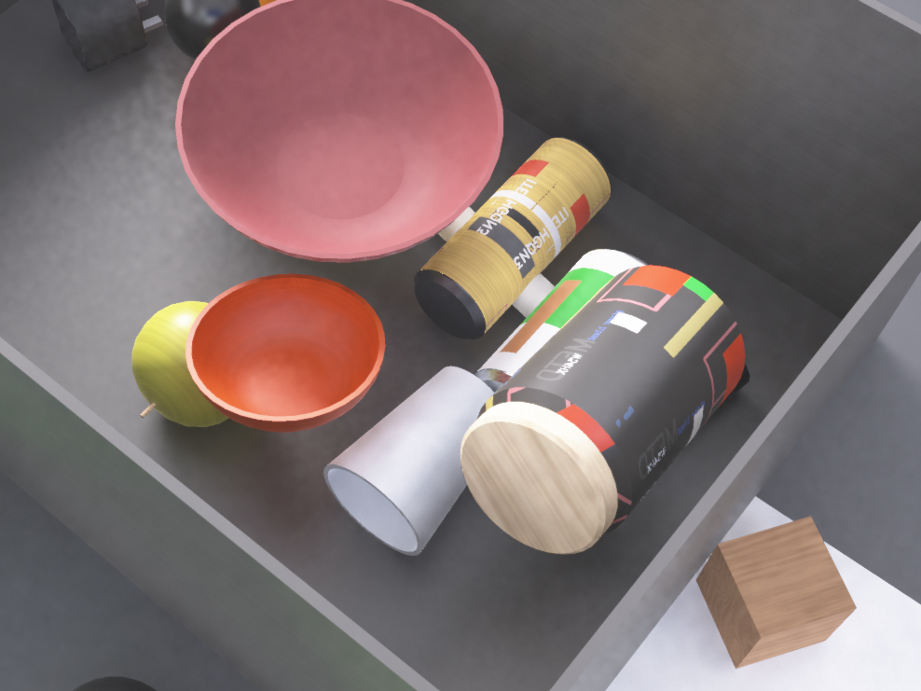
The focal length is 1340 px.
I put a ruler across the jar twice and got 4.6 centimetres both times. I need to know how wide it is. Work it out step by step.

Physical span = 4.6 cm, as given
There's nothing to calculate: the width is 4.6 cm.
